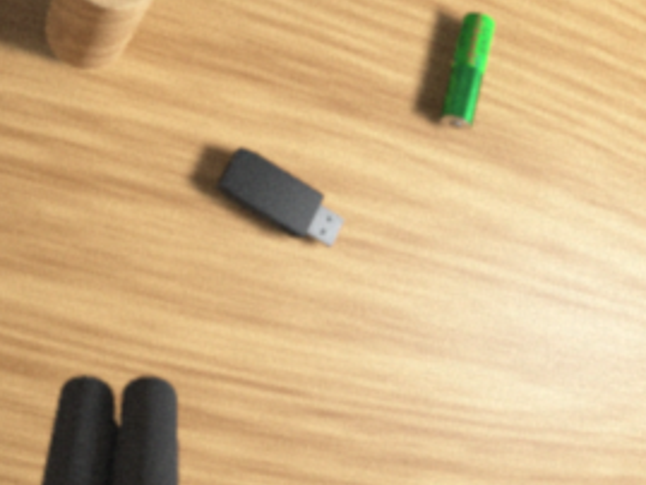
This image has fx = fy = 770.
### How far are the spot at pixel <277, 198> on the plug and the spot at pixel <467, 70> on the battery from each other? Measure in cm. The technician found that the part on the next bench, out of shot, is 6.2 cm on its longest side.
A straight line from the spot at pixel <277, 198> on the plug to the spot at pixel <467, 70> on the battery would be 10 cm long.

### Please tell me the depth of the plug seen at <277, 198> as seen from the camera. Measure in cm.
The distance between the lens and the plug seen at <277, 198> is 27.5 cm.

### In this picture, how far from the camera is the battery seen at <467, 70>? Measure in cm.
The camera depth at the battery seen at <467, 70> is 30.9 cm.

